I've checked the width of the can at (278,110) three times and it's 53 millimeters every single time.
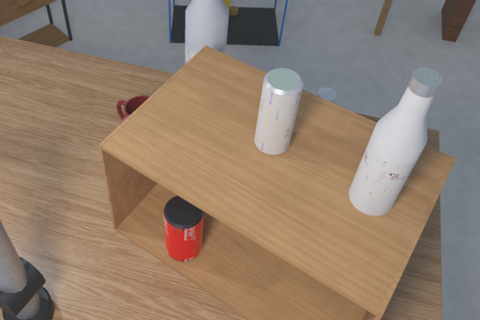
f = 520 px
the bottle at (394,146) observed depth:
648 millimeters
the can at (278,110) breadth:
53 millimeters
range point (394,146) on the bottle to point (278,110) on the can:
169 millimeters
